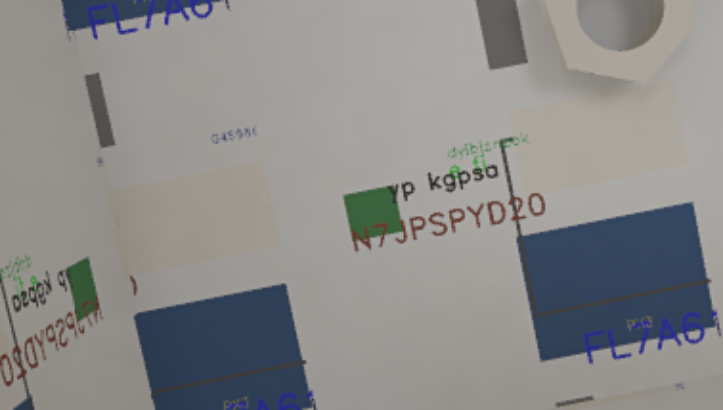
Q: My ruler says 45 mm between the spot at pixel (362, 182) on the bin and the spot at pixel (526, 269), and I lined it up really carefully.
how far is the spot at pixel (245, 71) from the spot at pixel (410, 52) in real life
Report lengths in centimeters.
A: 4 centimetres.
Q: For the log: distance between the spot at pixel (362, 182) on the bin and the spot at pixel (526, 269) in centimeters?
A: 4.5 centimetres.
